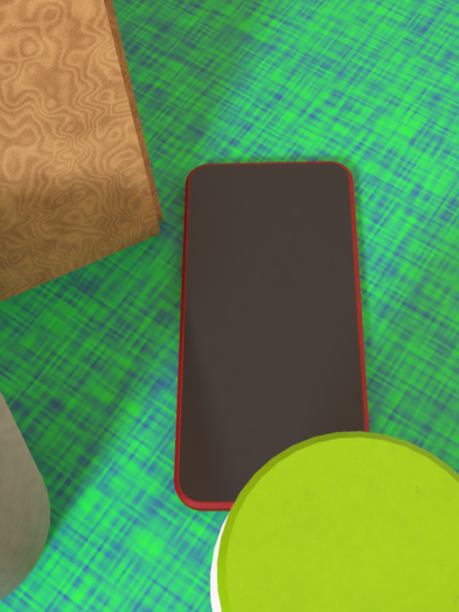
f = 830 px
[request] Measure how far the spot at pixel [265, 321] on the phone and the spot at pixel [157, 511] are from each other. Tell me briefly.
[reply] Close to 82 mm.
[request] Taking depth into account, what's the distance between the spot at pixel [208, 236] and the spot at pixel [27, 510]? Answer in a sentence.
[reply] That's roughly 135 mm.
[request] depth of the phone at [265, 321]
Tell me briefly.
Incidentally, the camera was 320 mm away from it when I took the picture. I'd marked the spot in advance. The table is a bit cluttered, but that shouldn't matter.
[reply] 320 mm from the camera.
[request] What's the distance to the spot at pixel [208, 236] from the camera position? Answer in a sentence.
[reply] The camera is 337 mm from the spot at pixel [208, 236].
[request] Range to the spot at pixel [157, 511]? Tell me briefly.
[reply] 299 mm.
